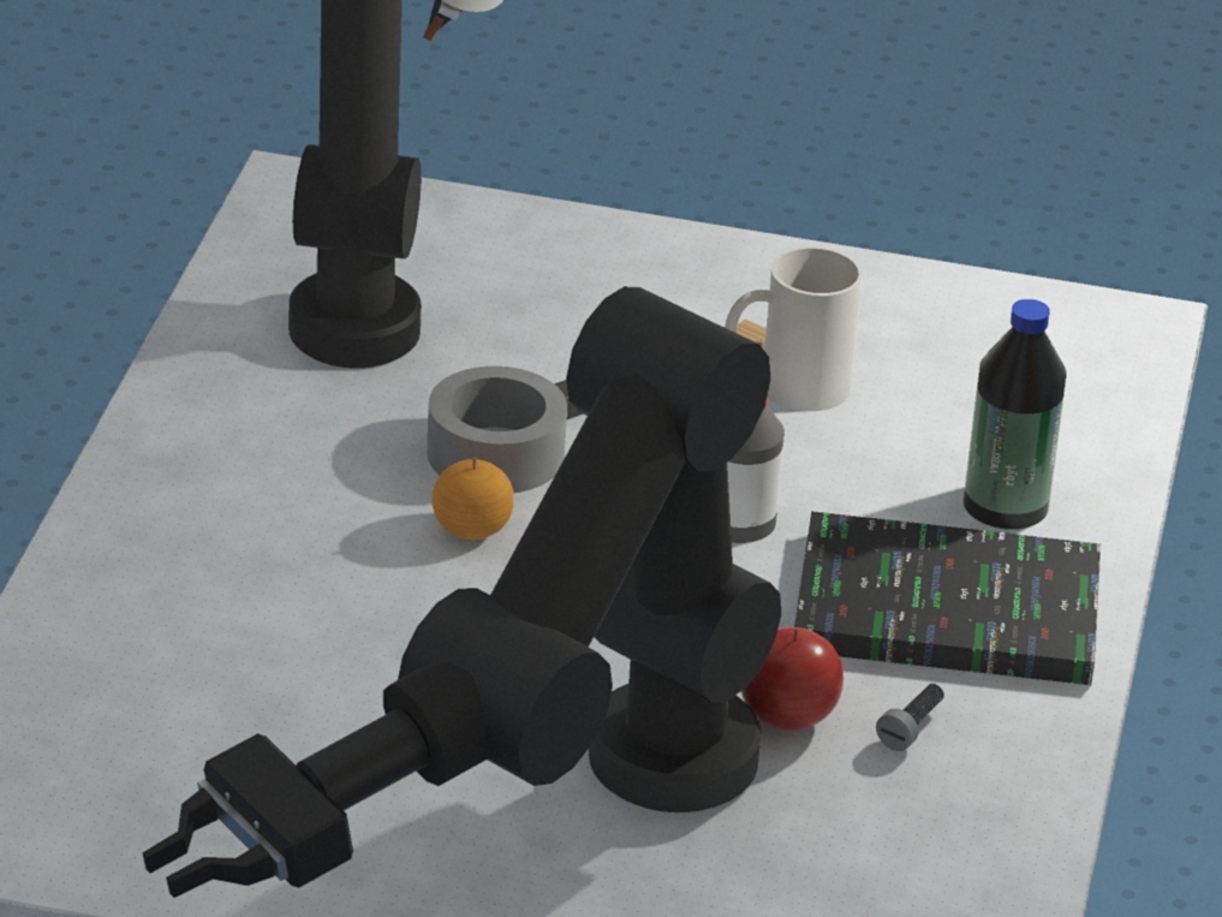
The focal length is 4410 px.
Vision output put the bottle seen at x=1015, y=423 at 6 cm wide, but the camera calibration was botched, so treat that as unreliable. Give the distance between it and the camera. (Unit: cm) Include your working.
Physical size: about 6.7 cm
Opposite edges: (974, 408), (1060, 419)
Size in the image = sqrt((1060 - 974)^2 + (419 - 408)^2) = 87 px
Distance = focal length * physical size / size in the image = 4410 * 6.7 / 87 = 339.6 cm
